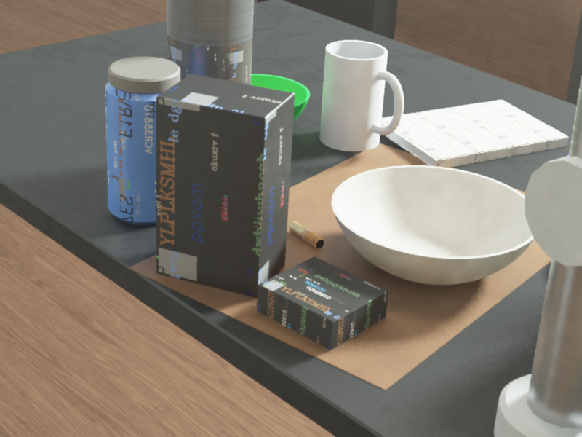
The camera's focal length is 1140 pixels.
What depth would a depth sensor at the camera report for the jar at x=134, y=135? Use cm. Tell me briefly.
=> About 106.3 centimetres.
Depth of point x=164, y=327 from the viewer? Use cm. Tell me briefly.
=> 257.2 centimetres.
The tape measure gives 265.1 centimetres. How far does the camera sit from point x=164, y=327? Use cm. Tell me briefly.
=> From what you told me, 265.1 centimetres.
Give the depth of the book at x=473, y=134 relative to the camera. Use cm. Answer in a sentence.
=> The depth is 137.5 centimetres.
